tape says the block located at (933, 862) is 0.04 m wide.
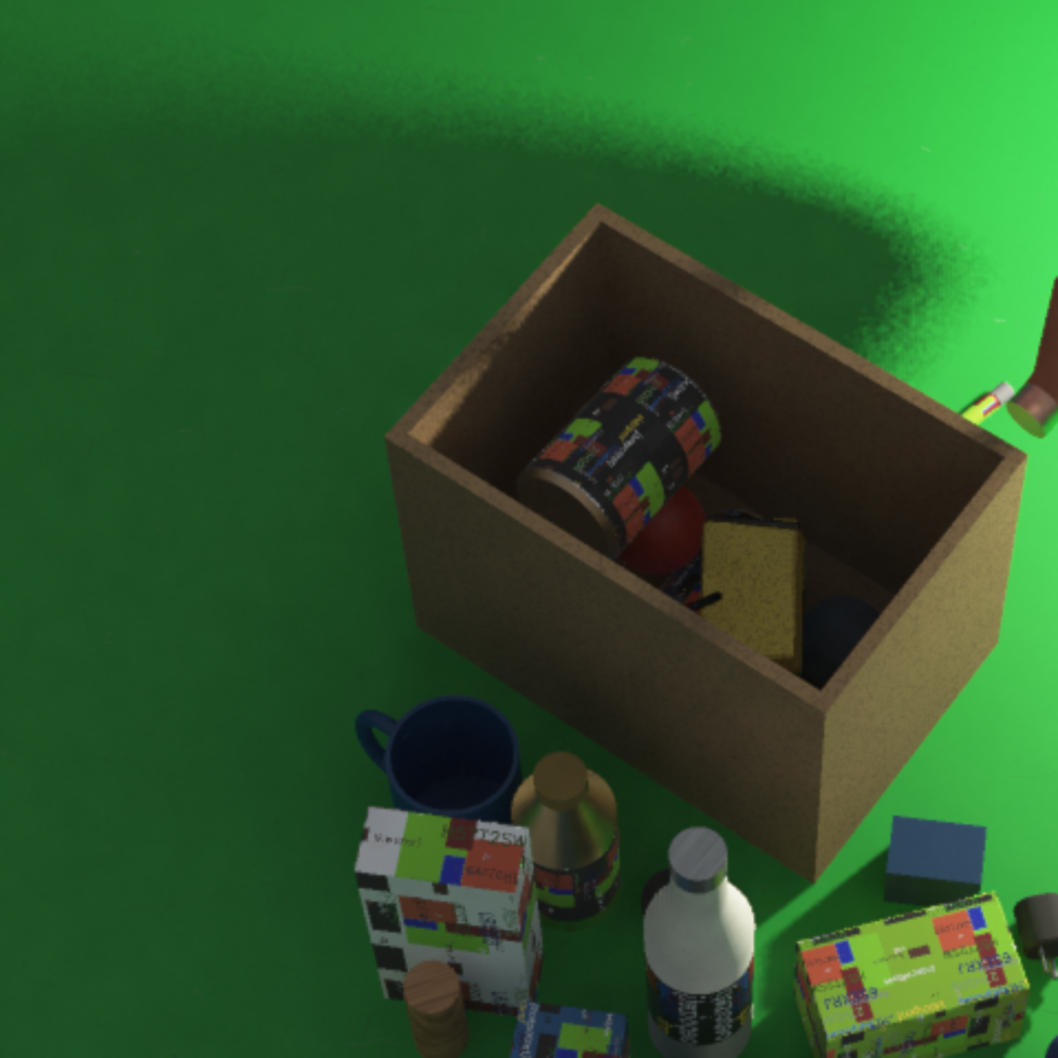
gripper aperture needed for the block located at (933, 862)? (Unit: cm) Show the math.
Physical span = 4.0 cm (as stated)
No estimate is needed, so the answer is 4.0 cm.
